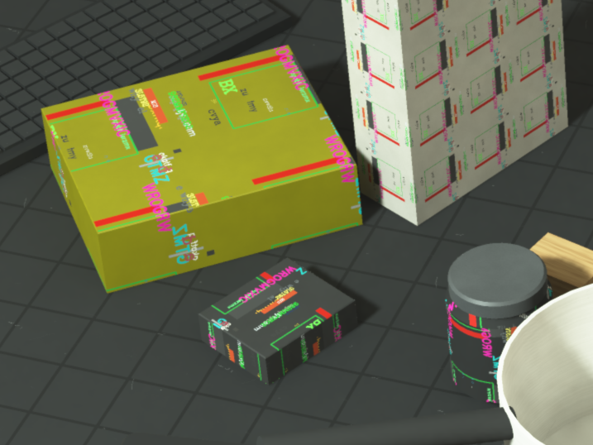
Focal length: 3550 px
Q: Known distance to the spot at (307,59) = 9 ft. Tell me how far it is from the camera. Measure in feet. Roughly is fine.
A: 9 ft.
